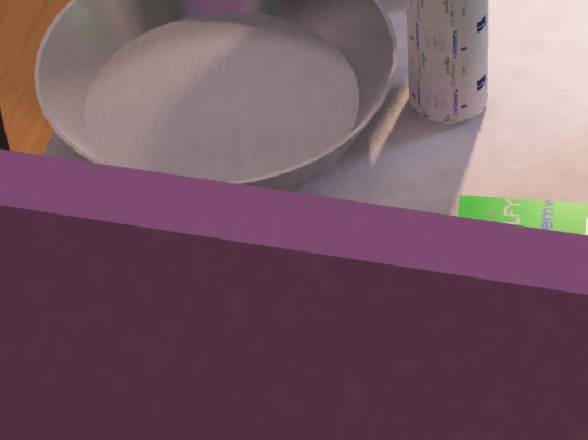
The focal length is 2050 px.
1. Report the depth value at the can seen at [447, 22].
Approx. 129 centimeters
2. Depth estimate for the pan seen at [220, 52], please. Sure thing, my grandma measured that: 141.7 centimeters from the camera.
141.7 centimeters
